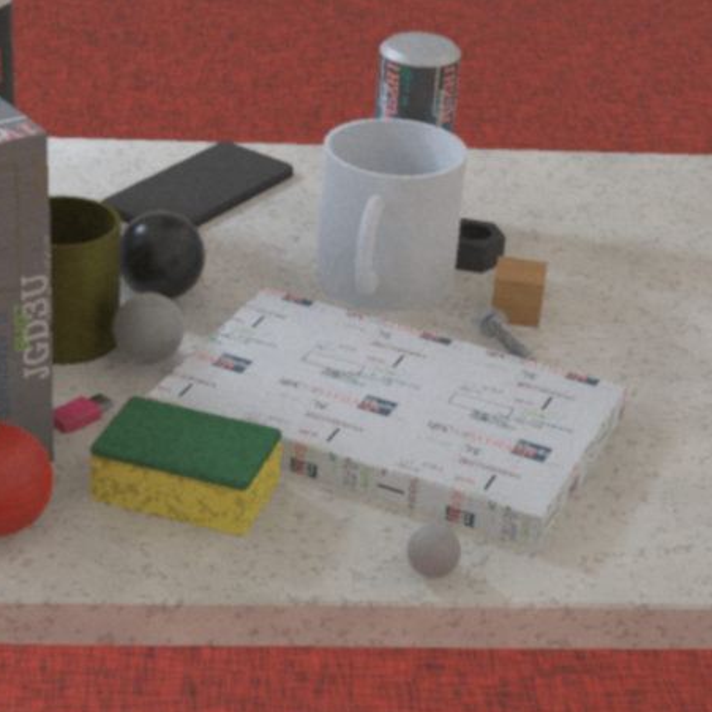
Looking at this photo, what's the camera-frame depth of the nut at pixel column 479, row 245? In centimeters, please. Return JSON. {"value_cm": 124.8}
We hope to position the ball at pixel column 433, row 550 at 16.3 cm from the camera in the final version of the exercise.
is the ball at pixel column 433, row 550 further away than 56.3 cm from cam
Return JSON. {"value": true}
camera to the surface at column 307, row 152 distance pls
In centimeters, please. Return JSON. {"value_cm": 140.8}
